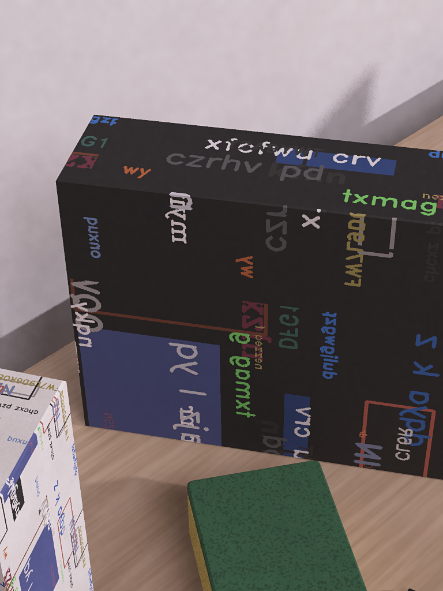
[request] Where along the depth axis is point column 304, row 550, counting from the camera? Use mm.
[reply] ~549 millimeters
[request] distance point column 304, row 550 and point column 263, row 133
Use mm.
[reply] ~200 millimeters
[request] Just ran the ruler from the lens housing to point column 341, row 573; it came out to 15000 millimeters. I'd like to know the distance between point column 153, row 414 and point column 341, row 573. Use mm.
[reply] ~152 millimeters
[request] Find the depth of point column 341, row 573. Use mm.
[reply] That 15000 millimeters doesn't fit this picture. I'd estimate 539 millimeters.
